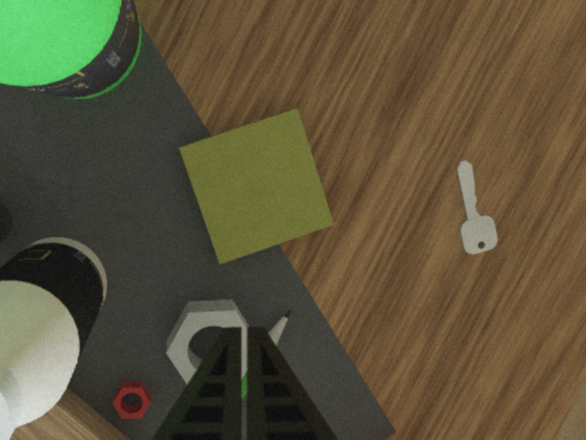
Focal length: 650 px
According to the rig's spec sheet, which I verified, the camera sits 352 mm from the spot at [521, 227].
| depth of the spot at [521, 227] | 352 mm |
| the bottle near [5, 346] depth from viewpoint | 189 mm |
